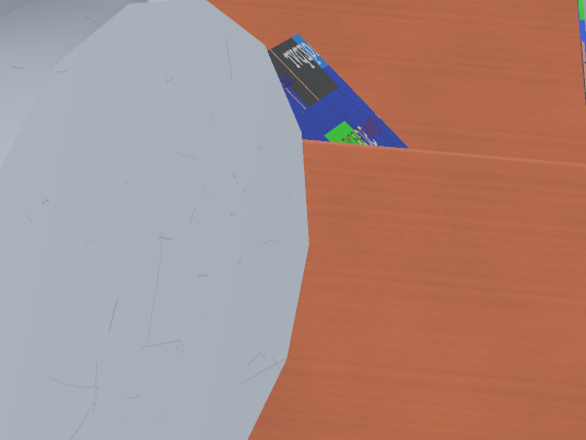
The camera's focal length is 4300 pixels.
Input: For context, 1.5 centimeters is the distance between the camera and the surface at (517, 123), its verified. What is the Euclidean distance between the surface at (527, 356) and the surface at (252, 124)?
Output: ~19.8 centimeters
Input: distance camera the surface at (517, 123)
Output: That 1.5 centimeters doesn't fit this picture. I'd estimate 136.5 centimeters.
